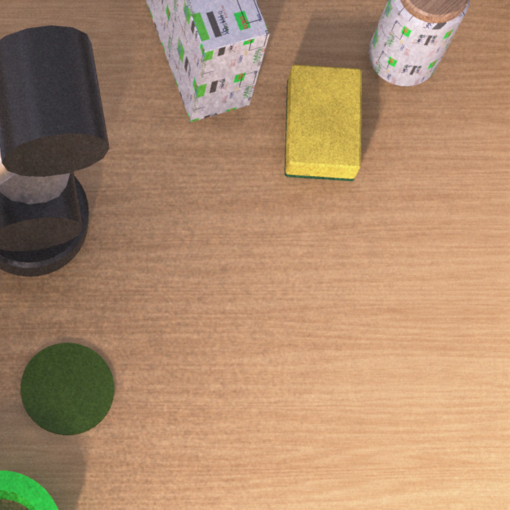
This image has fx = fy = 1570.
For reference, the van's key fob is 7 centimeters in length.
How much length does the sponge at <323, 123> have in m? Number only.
0.11
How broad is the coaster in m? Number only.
0.09
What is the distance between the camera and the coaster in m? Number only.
1.46
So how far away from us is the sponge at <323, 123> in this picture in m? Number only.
1.51
